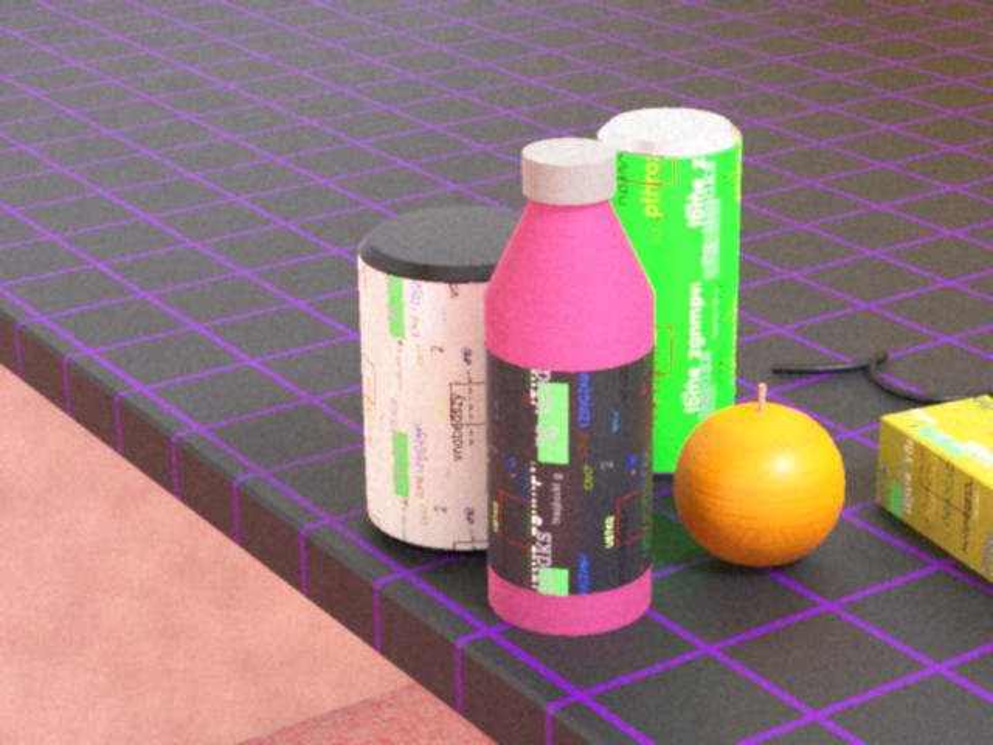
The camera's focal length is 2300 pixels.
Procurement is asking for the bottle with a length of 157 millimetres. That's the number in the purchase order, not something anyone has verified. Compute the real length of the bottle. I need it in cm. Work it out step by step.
Distance ≈ 75.4 cm
Endpoints: (569, 138), (569, 634)
Size in pixels = 634 − 138 = 496 px
Real size = distance × size in pixels / focal length = 75.4 × 496 / 2300 = 16.3 cm
